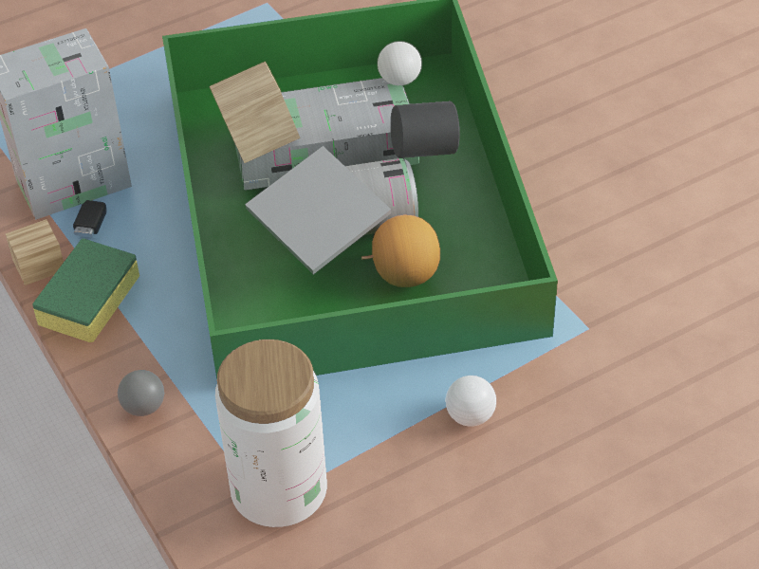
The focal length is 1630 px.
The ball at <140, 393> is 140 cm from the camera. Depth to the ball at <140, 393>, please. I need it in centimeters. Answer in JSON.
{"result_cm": 140}
